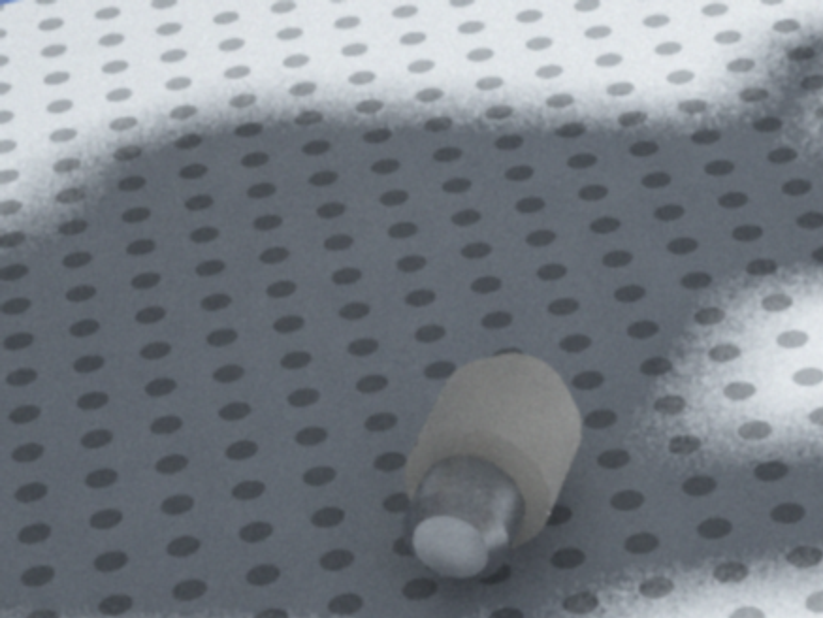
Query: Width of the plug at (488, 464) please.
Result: 2.2 centimeters
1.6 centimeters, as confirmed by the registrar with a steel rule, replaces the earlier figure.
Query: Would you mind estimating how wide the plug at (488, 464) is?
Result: 1.6 centimeters
